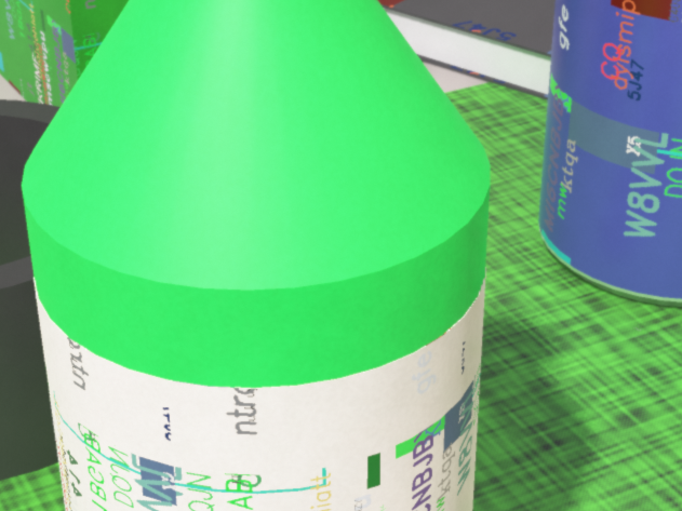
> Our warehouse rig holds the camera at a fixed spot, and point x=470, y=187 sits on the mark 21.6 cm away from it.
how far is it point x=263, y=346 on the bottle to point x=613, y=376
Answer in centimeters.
18.2 cm
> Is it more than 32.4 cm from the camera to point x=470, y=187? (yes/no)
No
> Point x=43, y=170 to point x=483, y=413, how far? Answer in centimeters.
16.5 cm
